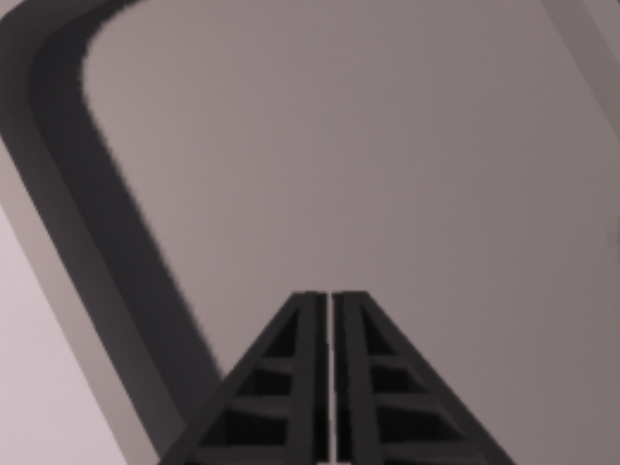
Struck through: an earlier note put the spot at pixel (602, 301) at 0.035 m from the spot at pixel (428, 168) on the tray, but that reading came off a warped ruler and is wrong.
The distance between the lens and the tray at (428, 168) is 0.219 m.
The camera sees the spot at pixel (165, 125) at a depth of 0.223 m.
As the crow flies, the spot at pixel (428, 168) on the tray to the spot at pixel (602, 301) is 0.061 m.
